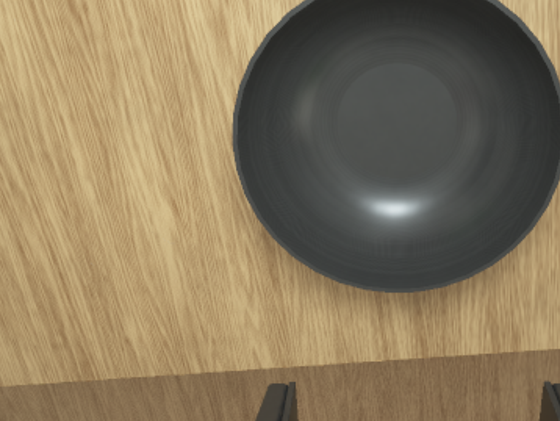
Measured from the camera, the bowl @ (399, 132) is 40.1 cm away.
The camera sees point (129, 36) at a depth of 41.3 cm.
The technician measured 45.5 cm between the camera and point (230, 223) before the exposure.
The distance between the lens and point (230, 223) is 45.5 cm.
